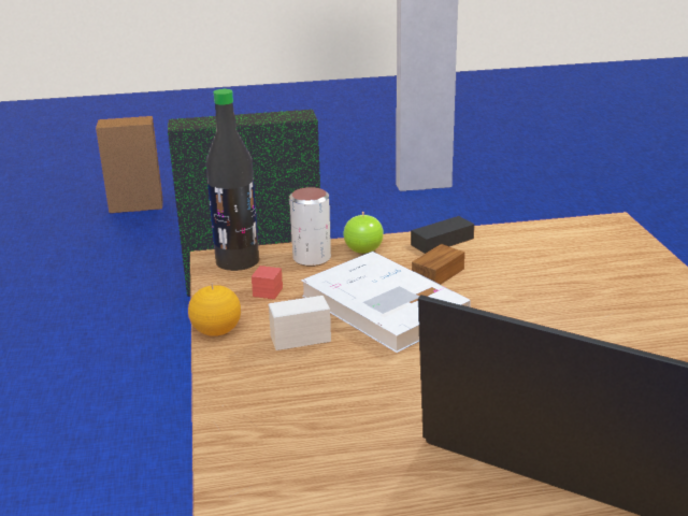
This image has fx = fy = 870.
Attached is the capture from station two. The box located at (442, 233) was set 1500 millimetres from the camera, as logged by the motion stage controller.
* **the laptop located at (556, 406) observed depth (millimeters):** 913
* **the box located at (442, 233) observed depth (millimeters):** 1500
